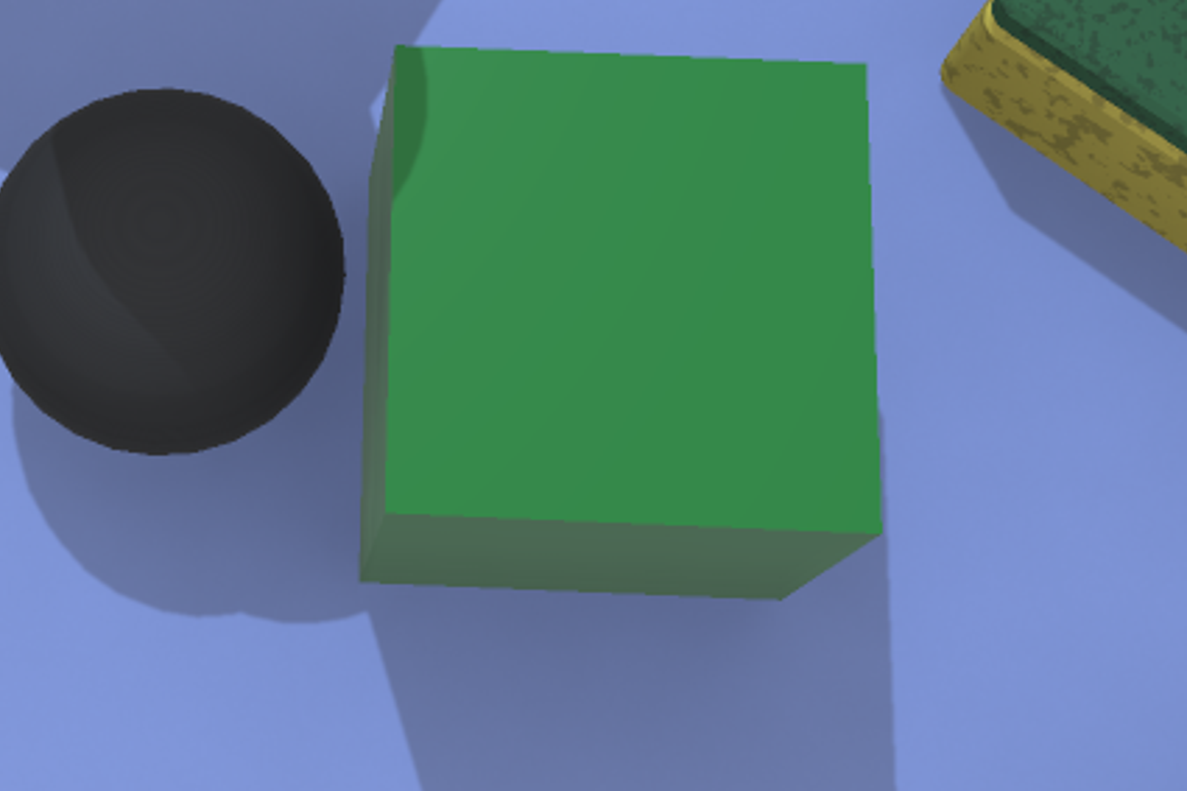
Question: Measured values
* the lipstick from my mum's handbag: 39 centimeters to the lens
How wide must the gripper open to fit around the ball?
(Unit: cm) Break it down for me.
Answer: Distance from the camera ~ 30.3 cm
Endpoints: (32, 143), (288, 400)
Size in pixels = sqrt((288 - 32)**2 + (400 - 143)**2) = 363 px
Focal length ~ 2680 px
Physical size = distance from the camera * size in pixels / focal length = 30.3 * 363 / 2680 = 4.1 cm
